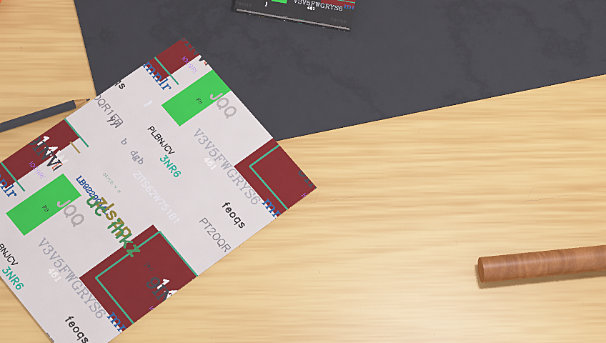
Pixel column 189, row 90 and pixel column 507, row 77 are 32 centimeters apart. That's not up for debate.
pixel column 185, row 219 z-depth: 169 centimeters.
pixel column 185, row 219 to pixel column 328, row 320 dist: 17 centimeters.
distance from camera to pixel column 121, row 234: 168 centimeters.
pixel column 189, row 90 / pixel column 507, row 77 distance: 32 centimeters.
